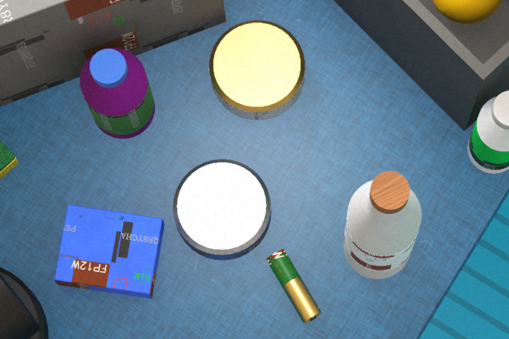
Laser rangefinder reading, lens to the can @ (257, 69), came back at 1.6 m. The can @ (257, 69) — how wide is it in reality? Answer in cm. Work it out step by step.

Depth = 160.0 cm (given)
Edges: (209, 69), (305, 69)
Size in pixels = 305 - 209 = 96 px
Focal length ≈ 1810 px
True size = depth · size in pixels / focal length = 160.0 · 96 / 1810 = 8.5 cm
